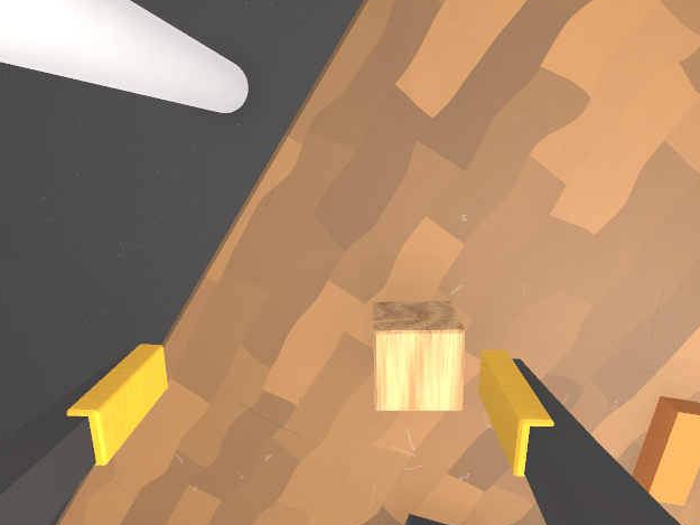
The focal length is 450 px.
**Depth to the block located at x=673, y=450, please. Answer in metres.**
around 0.202 m

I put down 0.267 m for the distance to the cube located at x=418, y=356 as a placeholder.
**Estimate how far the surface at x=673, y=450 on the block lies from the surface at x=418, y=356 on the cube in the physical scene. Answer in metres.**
around 0.132 m

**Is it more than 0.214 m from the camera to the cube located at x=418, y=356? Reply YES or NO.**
NO

